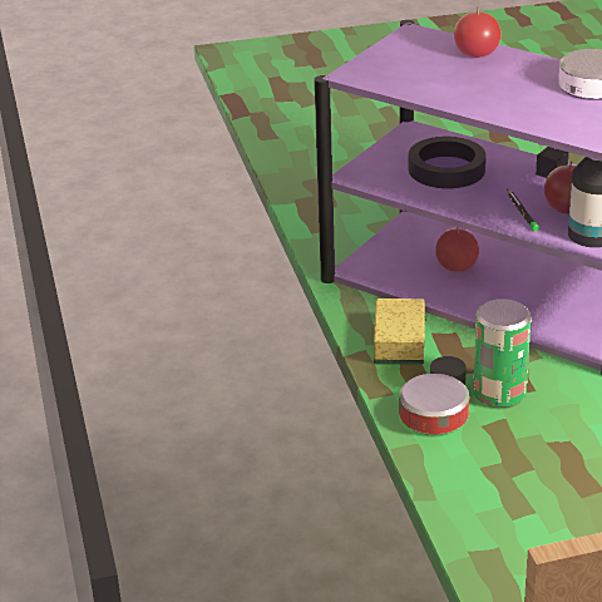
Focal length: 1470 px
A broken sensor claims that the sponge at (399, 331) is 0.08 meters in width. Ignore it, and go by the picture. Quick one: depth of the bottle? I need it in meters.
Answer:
1.79 meters.
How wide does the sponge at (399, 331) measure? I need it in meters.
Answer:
0.06 meters.
